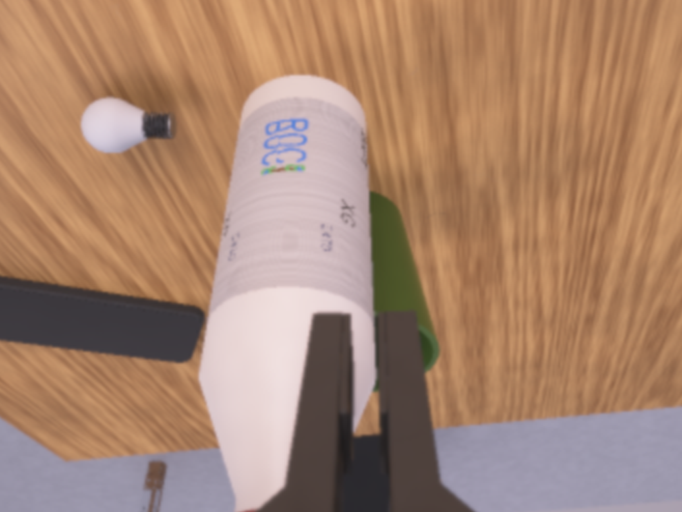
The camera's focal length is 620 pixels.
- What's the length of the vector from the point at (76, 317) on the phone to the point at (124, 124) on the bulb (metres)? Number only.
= 0.19
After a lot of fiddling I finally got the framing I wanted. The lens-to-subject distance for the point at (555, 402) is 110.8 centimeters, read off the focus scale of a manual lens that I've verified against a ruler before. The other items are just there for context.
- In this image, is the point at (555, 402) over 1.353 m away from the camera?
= No
